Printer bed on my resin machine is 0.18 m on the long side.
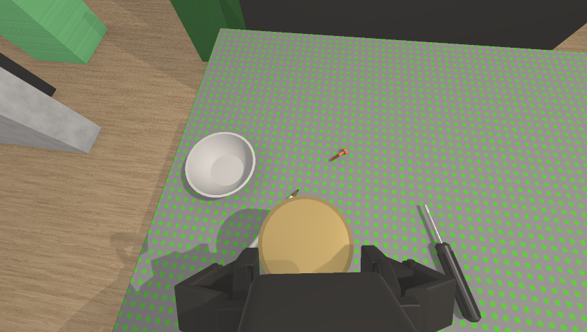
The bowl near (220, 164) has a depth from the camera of 0.303 m.
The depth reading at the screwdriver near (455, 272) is 0.236 m.
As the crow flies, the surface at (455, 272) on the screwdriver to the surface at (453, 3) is 0.526 m.
